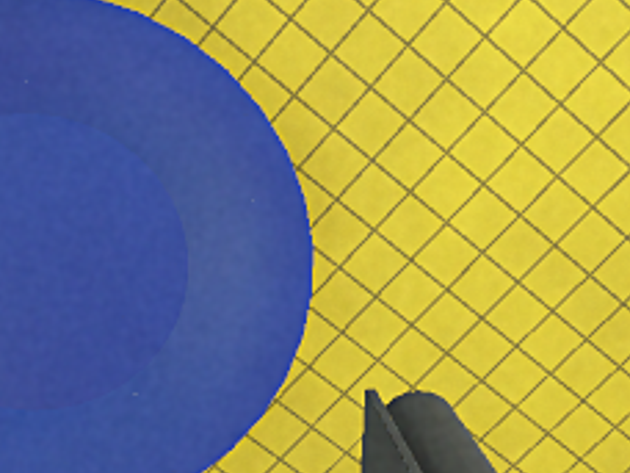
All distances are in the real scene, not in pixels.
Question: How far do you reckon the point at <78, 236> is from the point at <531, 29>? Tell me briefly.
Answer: It comes to 17.8 centimetres.

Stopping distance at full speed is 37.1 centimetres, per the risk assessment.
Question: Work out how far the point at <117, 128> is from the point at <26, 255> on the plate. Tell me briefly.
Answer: ~6 centimetres

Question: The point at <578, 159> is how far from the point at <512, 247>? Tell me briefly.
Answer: About 4 centimetres apart.

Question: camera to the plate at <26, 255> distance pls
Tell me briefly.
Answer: The camera is 36.7 centimetres from the plate at <26, 255>.

